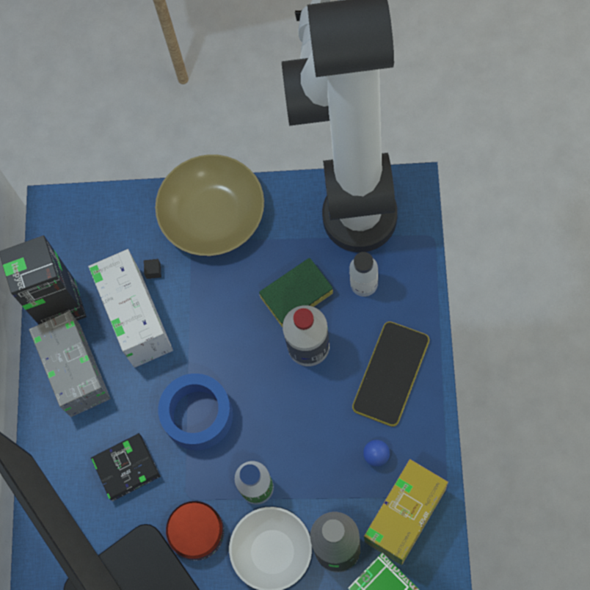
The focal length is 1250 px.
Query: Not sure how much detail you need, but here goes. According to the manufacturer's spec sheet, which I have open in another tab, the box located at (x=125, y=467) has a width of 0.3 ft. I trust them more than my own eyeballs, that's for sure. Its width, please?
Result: 0.3 ft.
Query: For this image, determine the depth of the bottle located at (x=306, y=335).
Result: 6.7 ft.
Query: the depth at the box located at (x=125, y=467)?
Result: 6.9 ft.
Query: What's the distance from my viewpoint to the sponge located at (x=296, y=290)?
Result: 7.1 ft.
